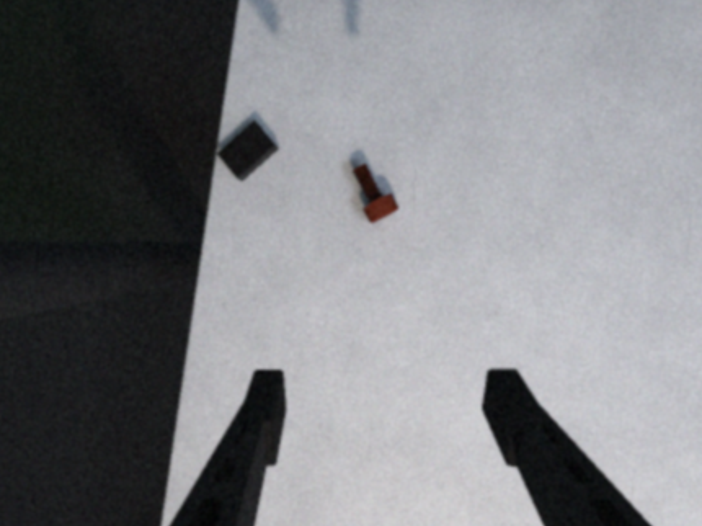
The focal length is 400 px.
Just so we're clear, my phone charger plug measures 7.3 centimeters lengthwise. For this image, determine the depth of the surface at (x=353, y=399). Roughly 39.2 centimeters
